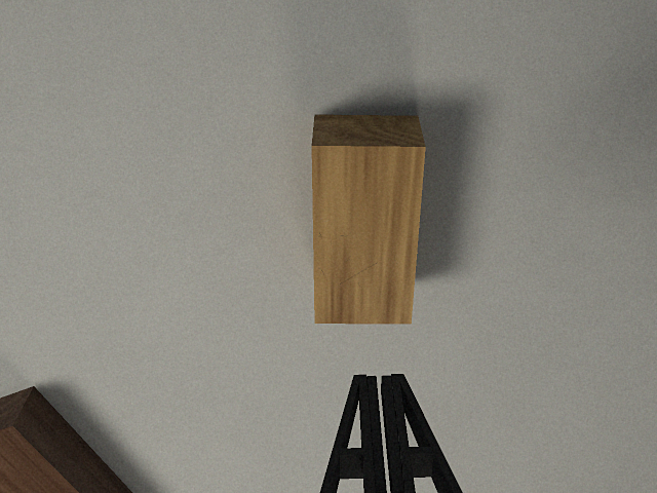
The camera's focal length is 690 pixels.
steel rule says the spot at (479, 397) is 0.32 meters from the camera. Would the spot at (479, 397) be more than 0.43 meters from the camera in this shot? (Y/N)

N

